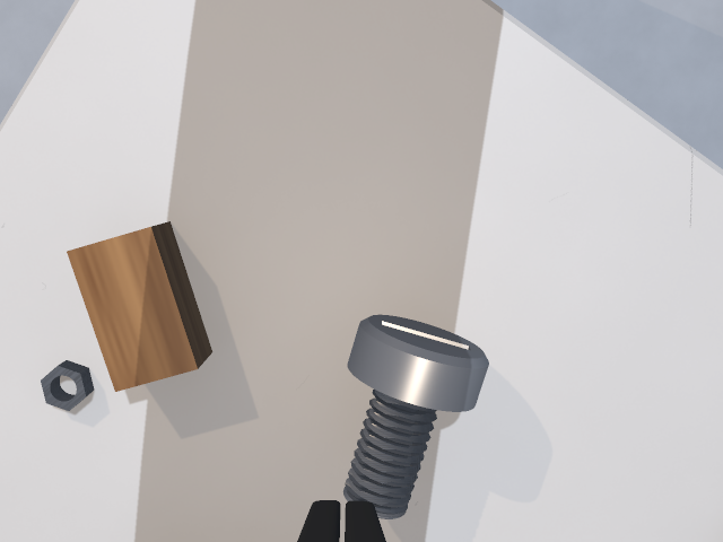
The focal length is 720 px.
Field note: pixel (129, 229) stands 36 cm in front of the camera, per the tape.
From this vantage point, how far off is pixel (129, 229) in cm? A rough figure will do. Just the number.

36

